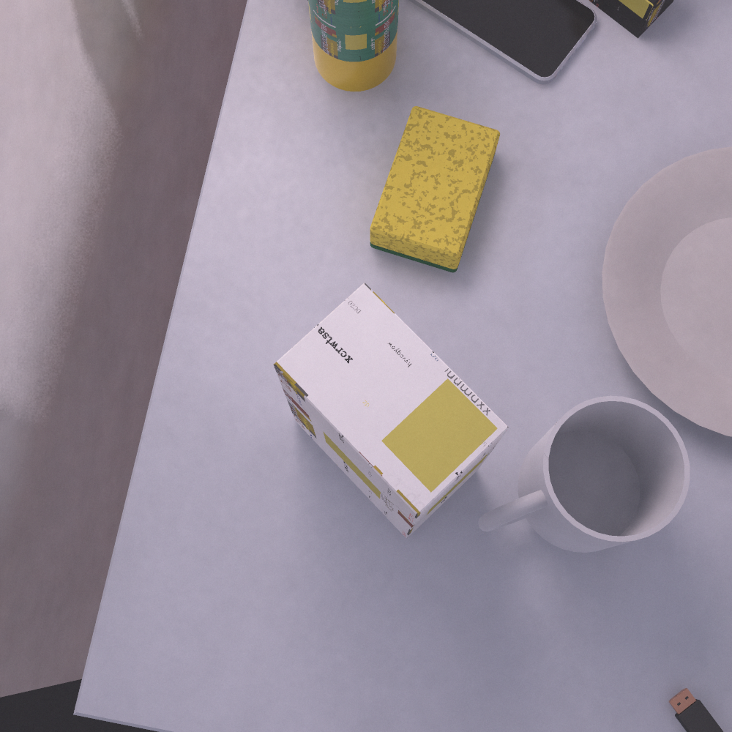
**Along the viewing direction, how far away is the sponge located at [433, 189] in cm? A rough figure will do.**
67 centimetres

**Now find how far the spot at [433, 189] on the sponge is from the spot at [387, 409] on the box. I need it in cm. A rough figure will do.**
22 centimetres

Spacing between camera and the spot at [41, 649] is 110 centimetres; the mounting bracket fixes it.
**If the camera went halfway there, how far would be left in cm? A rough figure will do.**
55 centimetres

